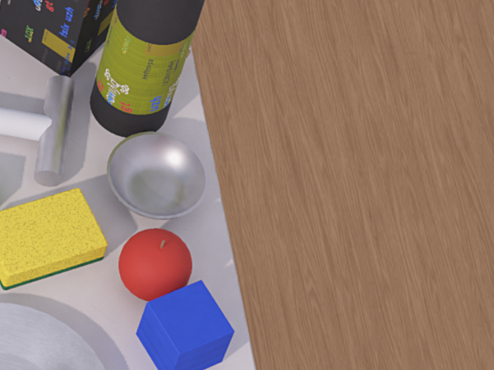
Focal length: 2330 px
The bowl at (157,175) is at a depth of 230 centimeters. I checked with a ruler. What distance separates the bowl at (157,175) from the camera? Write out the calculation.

Distance from the camera = 230.0 cm (as stated)
No estimate is needed, so the answer is 230.0 cm.
